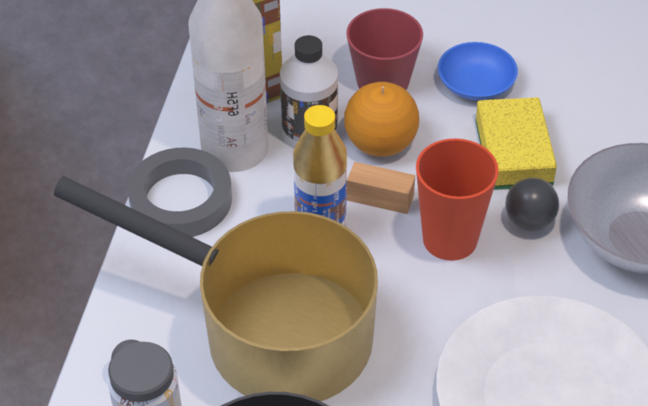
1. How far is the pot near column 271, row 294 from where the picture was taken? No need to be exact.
1.4 m
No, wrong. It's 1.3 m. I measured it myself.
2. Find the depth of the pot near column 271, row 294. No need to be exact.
1.3 m
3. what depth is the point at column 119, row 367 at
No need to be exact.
1.1 m
